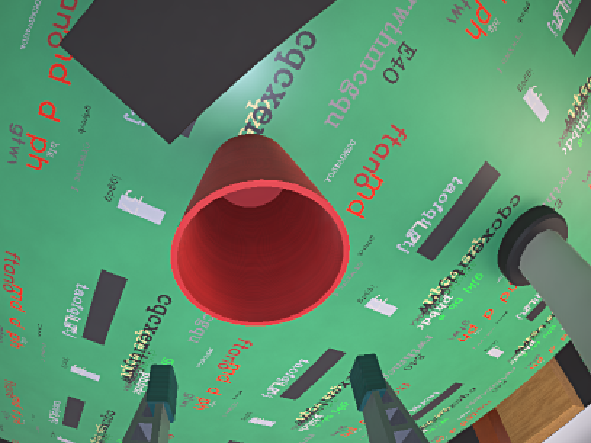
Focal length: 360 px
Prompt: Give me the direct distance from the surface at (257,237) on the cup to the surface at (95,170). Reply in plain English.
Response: The segment joining the surface at (257,237) on the cup and the surface at (95,170) has a length of 128 millimetres.

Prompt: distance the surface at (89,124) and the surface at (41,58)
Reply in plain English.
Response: The vector from the surface at (89,124) to the surface at (41,58) has a length of 60 millimetres.

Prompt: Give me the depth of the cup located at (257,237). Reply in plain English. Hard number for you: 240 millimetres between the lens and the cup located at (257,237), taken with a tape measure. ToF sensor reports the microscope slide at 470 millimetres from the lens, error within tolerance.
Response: The distance from the camera to the cup located at (257,237) is 240 millimetres.

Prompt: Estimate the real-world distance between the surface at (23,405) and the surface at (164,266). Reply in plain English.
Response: Going straight from the surface at (23,405) to the surface at (164,266) covers 380 millimetres.

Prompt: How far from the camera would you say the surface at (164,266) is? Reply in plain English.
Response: The surface at (164,266) sits 288 millimetres from the camera.

